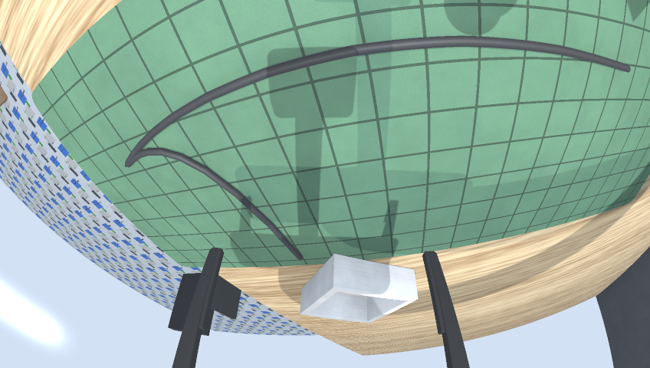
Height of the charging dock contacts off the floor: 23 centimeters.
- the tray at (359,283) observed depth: 25.1 centimeters
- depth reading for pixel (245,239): 25.3 centimeters
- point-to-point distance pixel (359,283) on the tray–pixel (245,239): 12 centimeters
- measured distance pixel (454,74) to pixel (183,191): 21.5 centimeters
